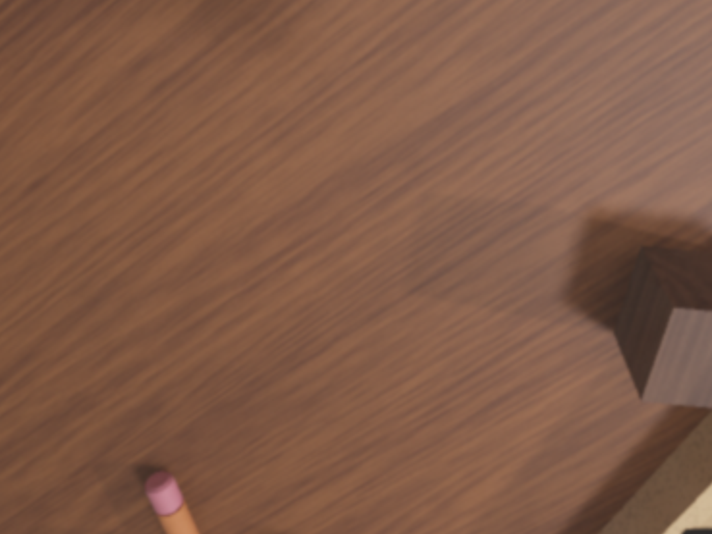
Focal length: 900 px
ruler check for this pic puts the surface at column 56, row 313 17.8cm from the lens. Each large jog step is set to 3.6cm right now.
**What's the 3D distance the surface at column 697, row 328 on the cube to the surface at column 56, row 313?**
11.9cm.

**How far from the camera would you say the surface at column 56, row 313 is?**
17.8cm.

